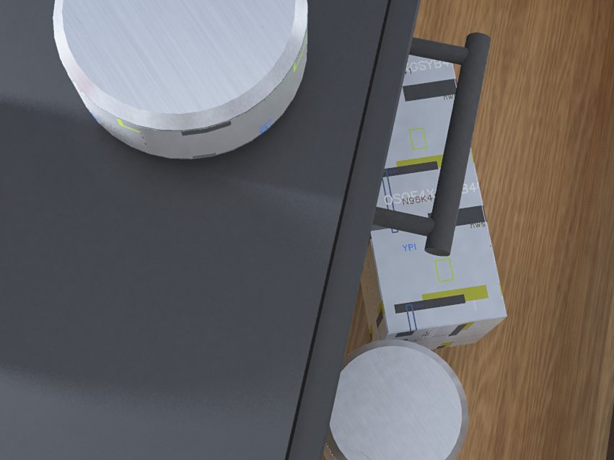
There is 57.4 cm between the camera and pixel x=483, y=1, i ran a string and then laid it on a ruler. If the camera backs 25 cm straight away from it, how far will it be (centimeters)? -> 82.4 cm
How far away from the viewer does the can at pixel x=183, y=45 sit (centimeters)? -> around 26.8 cm
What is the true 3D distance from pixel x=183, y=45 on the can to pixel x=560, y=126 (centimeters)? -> around 33.9 cm
